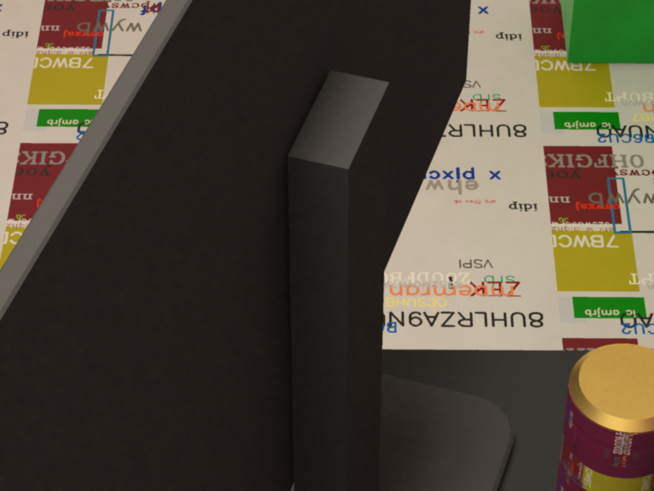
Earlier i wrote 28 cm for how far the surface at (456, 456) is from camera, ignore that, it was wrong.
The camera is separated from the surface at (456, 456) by 105 cm.
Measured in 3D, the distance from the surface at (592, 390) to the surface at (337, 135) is 18 cm.
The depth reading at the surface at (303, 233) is 84 cm.
